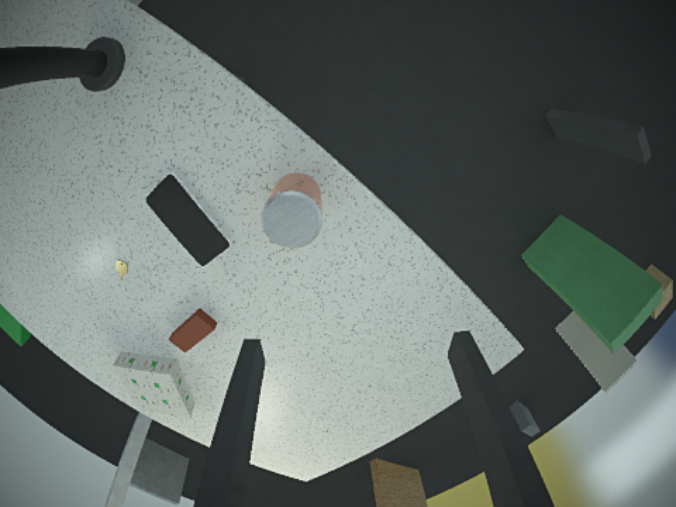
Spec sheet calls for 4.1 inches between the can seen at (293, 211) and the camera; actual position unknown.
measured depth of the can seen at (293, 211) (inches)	14.1
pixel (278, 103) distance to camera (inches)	47.4
